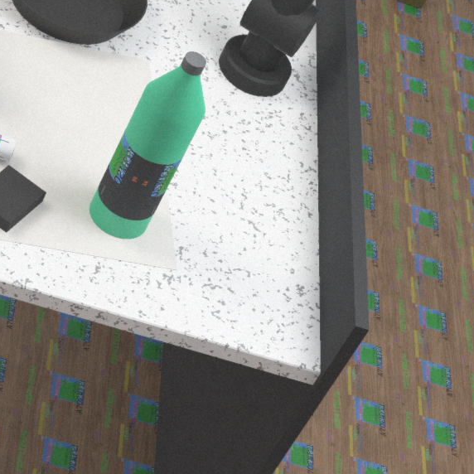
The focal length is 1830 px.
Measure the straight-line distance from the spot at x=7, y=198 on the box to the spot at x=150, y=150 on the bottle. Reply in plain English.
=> Around 22 cm, point to point.
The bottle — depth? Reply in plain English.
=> Depth: 246 cm.
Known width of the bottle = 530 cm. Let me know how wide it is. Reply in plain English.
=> About 9 cm, going by the photo. Is 530 cm a typo?
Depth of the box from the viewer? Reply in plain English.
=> Estimated at 253 cm.
